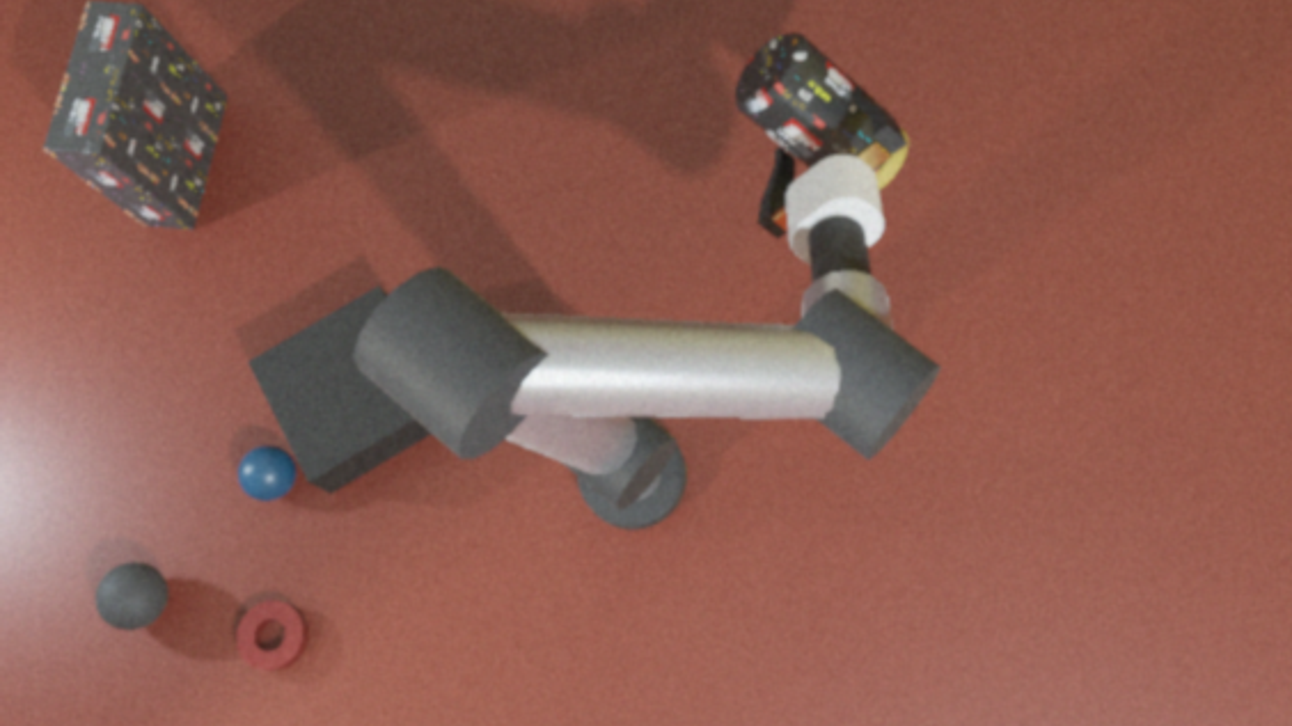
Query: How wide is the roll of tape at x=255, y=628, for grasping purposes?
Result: The roll of tape at x=255, y=628 measures 0.2 ft across.
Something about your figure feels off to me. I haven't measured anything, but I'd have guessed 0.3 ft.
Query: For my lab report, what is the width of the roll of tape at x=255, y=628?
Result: Measured across, the roll of tape at x=255, y=628 comes to 0.2 ft.
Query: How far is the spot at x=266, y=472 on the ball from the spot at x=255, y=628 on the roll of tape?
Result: The spot at x=266, y=472 on the ball and the spot at x=255, y=628 on the roll of tape are 0.5 ft apart.
